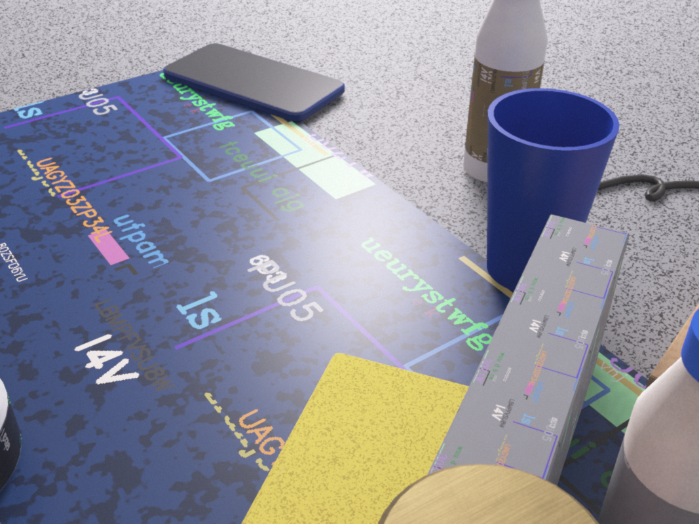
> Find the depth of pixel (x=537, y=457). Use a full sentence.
The depth at pixel (x=537, y=457) is 0.28 m.
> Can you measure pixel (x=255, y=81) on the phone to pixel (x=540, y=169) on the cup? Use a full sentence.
A string stretched from pixel (x=255, y=81) on the phone to pixel (x=540, y=169) on the cup would measure 0.32 m.
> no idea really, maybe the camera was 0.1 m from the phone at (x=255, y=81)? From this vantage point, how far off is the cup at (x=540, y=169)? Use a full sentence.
The range from the camera to the cup at (x=540, y=169) is 0.43 m.
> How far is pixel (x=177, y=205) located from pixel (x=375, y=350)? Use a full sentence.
In the real scene, pixel (x=177, y=205) and pixel (x=375, y=350) are separated by 0.19 m, point to point.
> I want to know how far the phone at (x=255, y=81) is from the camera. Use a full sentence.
The depth at the phone at (x=255, y=81) is 0.68 m.
